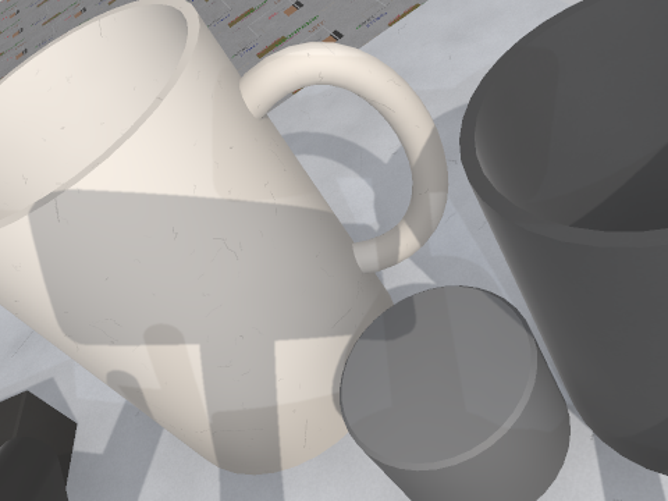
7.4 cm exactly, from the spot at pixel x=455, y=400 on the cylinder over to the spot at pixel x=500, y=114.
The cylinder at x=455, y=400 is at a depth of 18.7 cm.
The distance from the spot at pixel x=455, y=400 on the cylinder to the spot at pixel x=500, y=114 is 7.4 cm.
